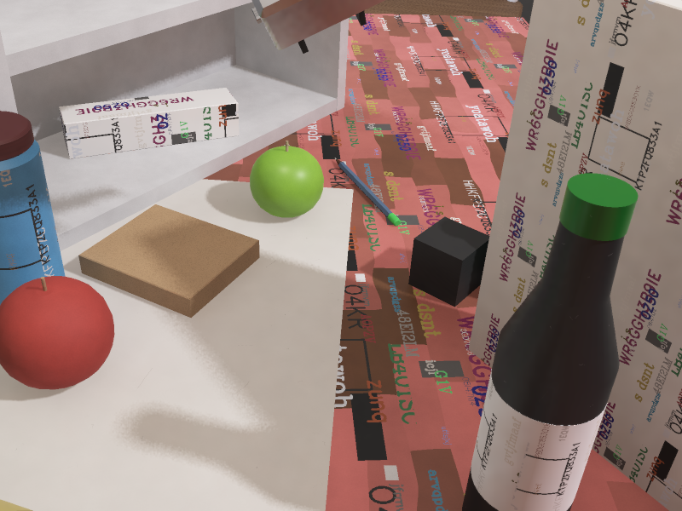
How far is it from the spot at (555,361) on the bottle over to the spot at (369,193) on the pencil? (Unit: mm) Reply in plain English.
Looks like 433 mm.
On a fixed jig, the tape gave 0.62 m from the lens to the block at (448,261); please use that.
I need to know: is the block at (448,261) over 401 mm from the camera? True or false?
True.
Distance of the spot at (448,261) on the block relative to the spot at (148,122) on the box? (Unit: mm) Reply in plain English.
368 mm
